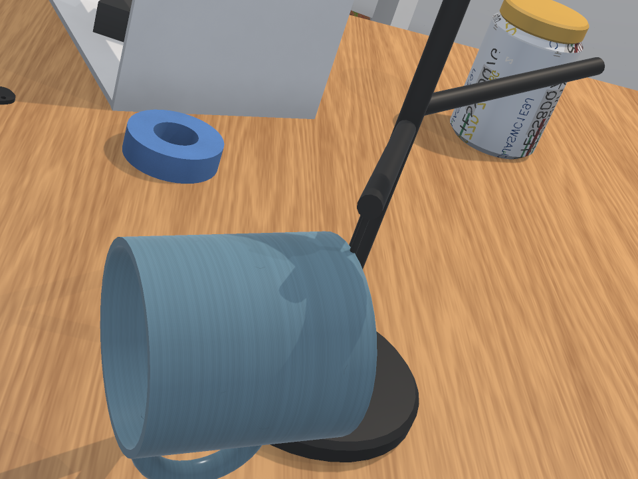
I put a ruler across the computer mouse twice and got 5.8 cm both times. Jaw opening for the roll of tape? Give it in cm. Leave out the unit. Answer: 6.6
